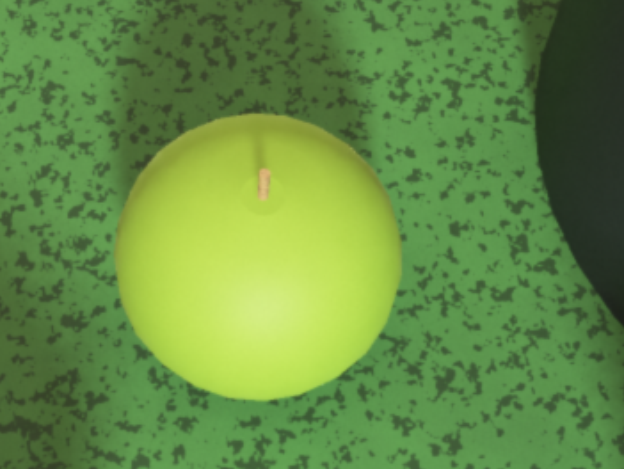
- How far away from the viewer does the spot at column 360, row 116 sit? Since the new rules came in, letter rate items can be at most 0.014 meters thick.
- 0.383 meters
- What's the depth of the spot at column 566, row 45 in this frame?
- 0.35 meters
